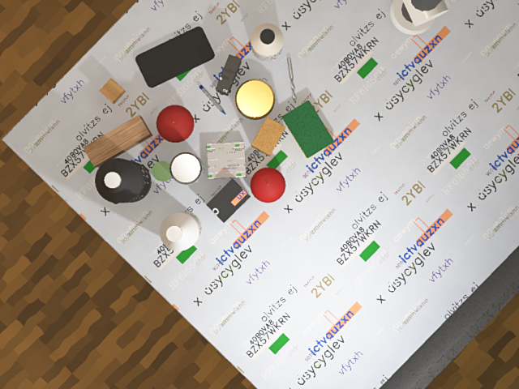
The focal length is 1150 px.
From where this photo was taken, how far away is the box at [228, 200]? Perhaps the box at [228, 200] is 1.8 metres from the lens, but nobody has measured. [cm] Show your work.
Real size ≈ 5.3 cm
Edge pixels: (219, 191), (236, 209)
Apparent size = √((236 − 219)² + (209 − 191)²) = 25 px
Distance = focal length × real size / apparent size = 1150 × 5.3 / 25 = 243.8 cm
